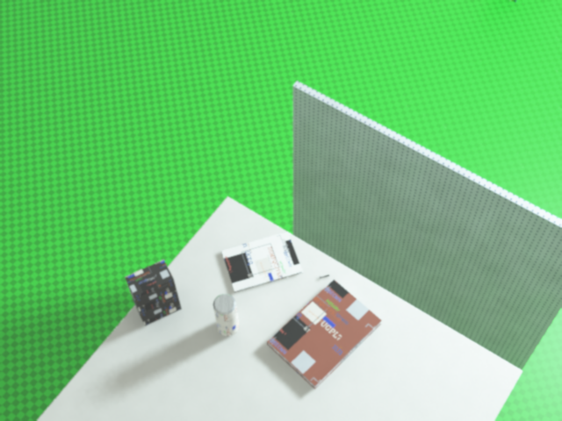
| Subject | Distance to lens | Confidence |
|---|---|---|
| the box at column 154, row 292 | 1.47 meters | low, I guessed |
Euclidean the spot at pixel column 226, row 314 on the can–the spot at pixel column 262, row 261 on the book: 0.25 meters
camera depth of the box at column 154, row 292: 1.98 meters
